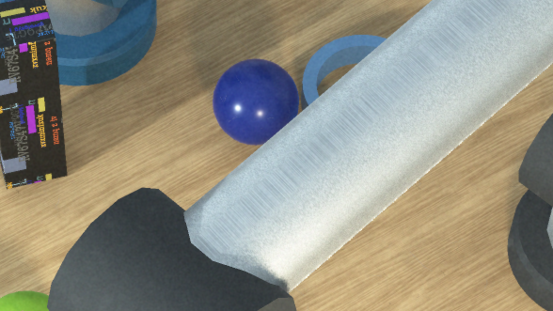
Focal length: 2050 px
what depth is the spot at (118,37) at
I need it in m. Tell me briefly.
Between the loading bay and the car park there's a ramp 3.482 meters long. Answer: Around 1.606 meters.
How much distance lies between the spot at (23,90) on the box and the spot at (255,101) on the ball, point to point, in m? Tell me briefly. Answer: About 0.184 meters.
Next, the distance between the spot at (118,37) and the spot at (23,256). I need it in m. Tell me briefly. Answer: Close to 0.195 meters.
